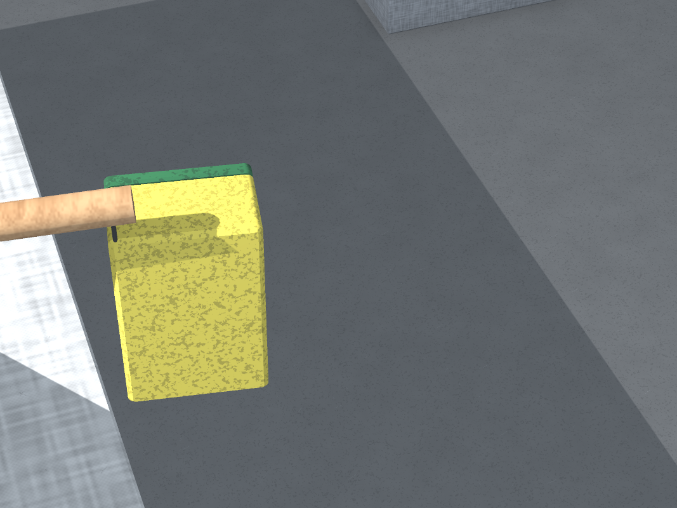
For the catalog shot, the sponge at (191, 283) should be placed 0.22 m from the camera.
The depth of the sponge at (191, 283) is 0.54 m.
